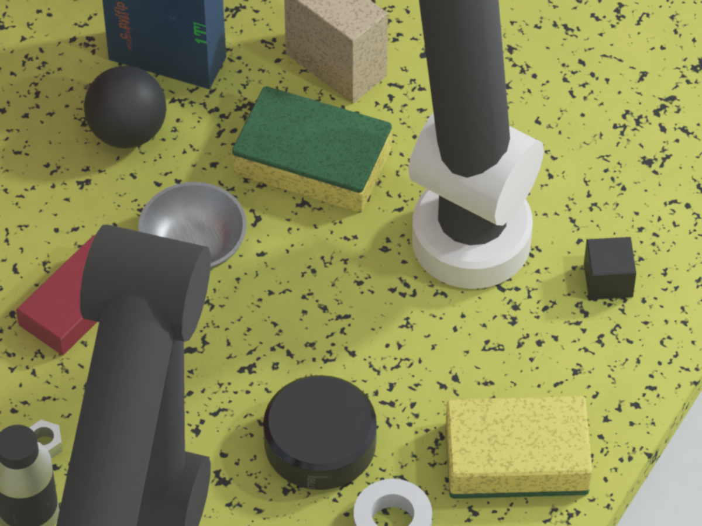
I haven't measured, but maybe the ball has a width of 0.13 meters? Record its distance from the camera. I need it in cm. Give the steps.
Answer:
Physical span ≈ 6.6 cm
Edges: (83, 107), (166, 107)
Span in pixels = 166 - 83 = 83 px
Focal length ≈ 2910 px
Distance from the camera = focal length * physical span / span in pixels = 2910 * 6.6 / 83 = 231.4 cm
